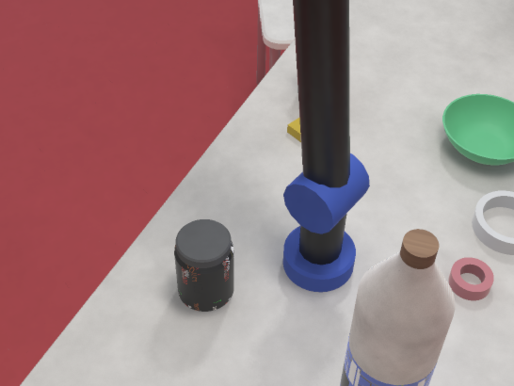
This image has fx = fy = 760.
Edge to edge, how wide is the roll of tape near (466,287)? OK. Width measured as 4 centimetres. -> 4 centimetres
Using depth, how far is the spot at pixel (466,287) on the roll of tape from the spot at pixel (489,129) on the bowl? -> 24.4 centimetres
